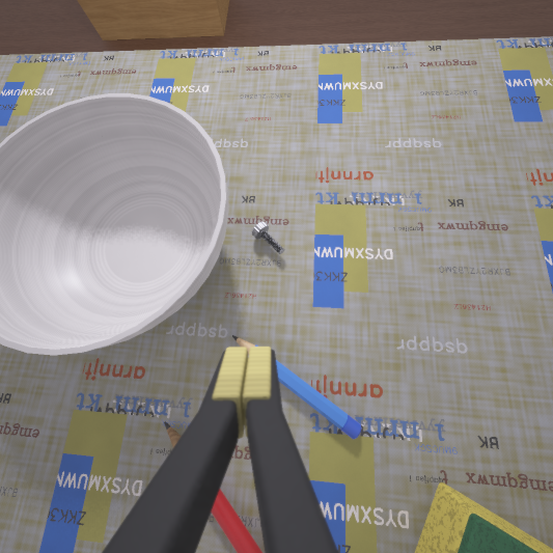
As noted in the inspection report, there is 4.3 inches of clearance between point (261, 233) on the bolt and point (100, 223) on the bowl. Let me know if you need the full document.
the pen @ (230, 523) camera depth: 4.4 inches.
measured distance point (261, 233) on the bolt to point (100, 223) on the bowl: 4.3 inches.
